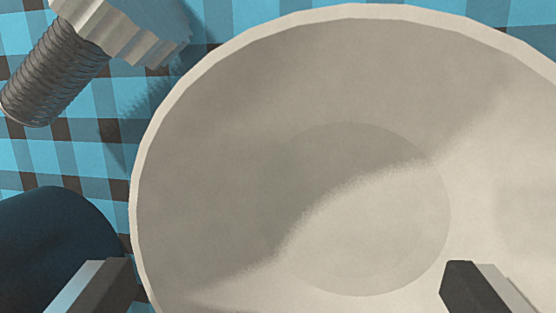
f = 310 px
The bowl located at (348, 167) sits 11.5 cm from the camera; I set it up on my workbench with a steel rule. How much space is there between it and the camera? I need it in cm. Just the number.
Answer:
11.5
